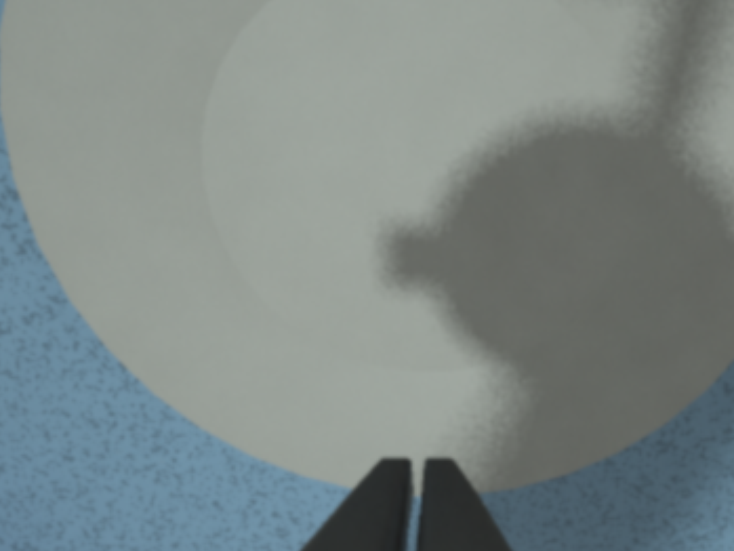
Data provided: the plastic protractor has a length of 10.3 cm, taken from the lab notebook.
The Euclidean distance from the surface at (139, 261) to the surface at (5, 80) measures 5.7 cm.
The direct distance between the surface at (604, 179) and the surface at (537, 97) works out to 3.1 cm.
